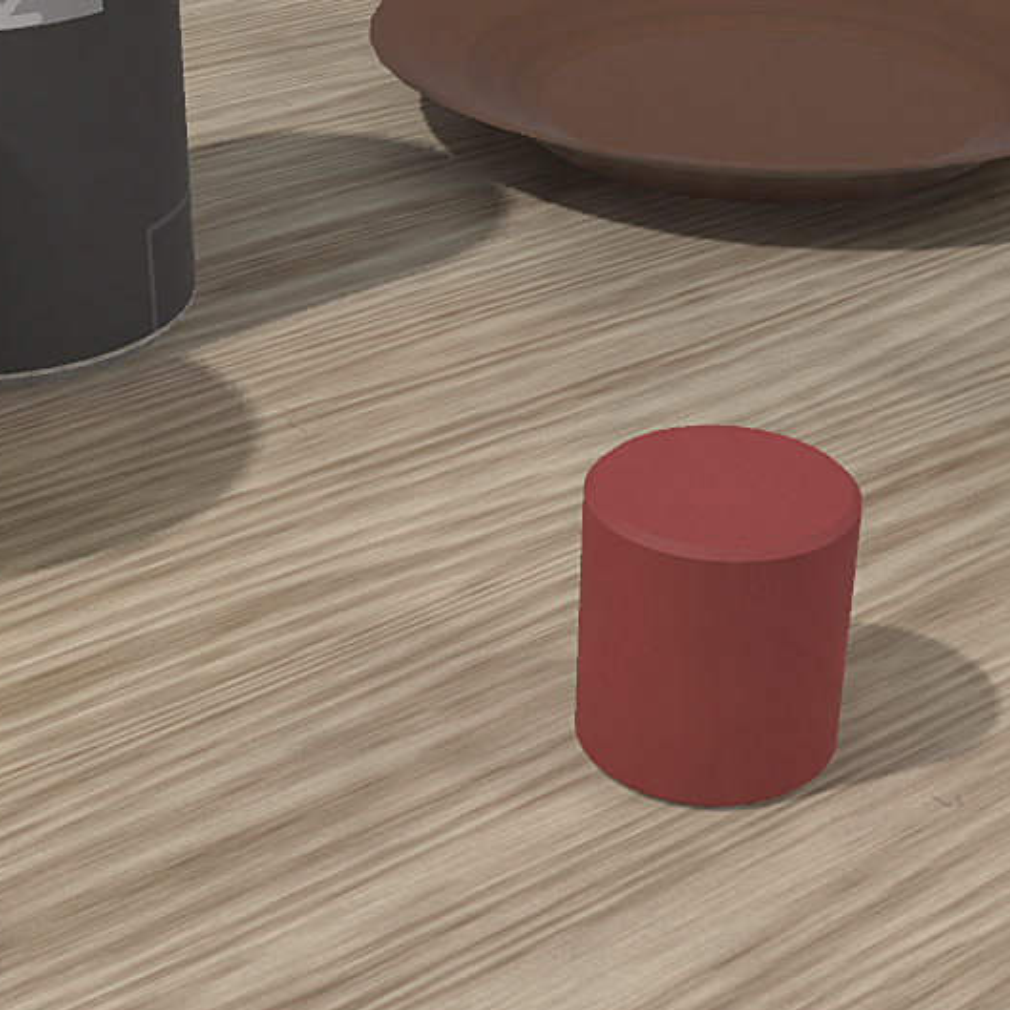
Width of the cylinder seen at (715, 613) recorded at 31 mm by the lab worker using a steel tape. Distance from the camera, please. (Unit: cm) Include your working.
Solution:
Actual span = 3.1 cm (given)
Edge pixels: (578, 611), (847, 621)
Span in the image = sqrt((847 - 578)**2 + (621 - 611)**2) = 269 px
Focal length ~ 2310 px
Depth = focal length * actual span / span in the image = 2310 * 3.1 / 269 = 26.6 cm
